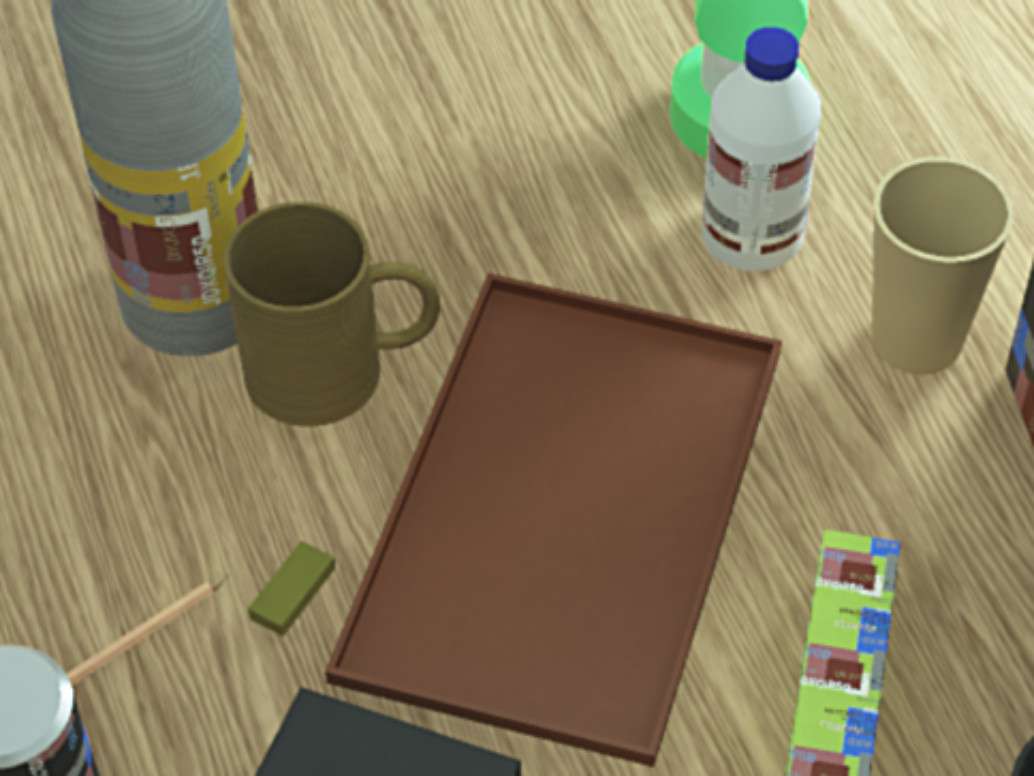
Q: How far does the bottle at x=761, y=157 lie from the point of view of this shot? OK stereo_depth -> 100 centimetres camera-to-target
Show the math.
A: Distance ≈ 100.0 cm (from the question)
There's nothing to calculate: the depth is 100.0 cm.
